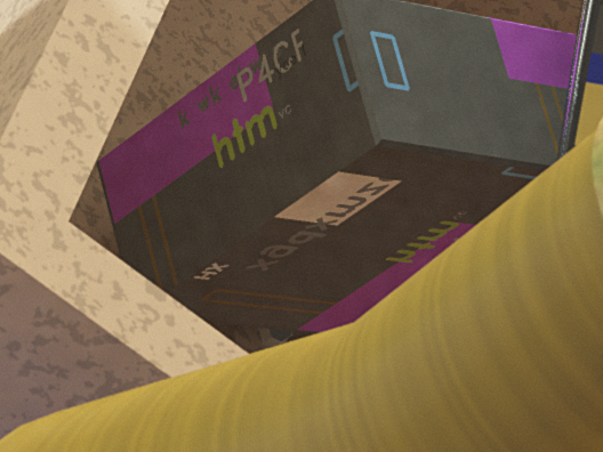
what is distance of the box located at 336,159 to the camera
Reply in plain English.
About 21.5 inches from the camera.

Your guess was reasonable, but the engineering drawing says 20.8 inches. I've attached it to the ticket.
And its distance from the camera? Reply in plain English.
20.8 inches.

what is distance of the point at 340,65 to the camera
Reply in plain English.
The depth is 20.8 inches.

